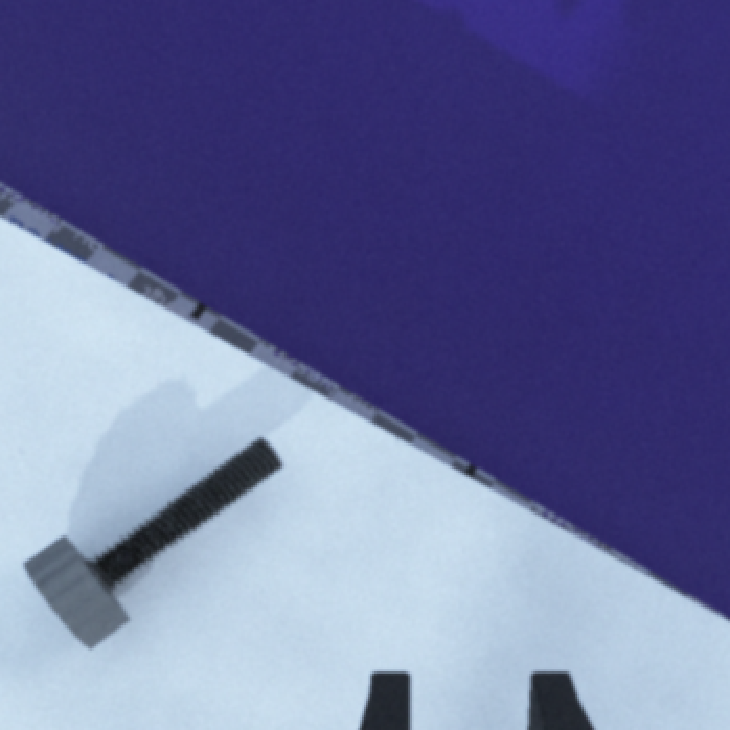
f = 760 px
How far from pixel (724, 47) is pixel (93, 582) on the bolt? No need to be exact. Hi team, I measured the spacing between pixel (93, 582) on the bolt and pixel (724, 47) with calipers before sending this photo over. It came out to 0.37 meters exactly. Using the given value, 0.37 meters.
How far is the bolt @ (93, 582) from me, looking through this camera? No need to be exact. 0.16 meters.
